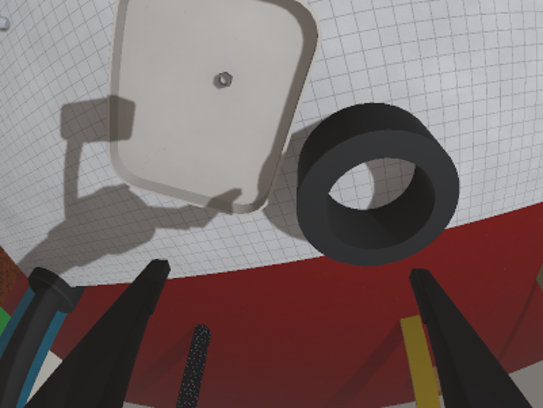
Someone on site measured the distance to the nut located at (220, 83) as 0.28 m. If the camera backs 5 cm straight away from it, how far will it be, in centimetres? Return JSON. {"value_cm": 33}
